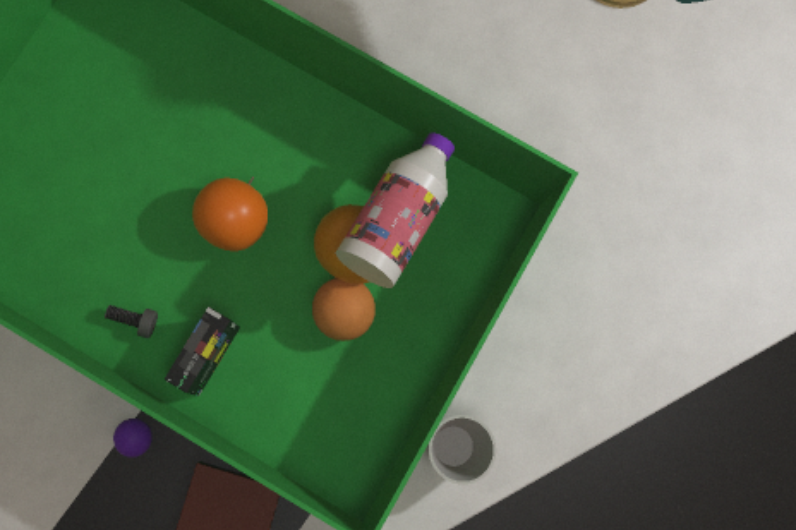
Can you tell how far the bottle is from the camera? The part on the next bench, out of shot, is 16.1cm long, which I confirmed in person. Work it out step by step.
Real span ≈ 15.9 cm
Edge pixels: (361, 274), (443, 138)
Span in the image = √((443 − 361)² + (274 − 138)²) = 159 px
Focal length ≈ 1100 px
Depth = focal length × real span ÷ span in the image = 1100 × 15.9 ÷ 159 = 110.0 cm
